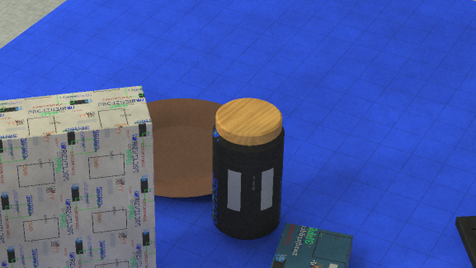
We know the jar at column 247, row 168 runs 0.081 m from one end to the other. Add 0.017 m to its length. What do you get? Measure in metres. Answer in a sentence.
It works out to 0.098 m.
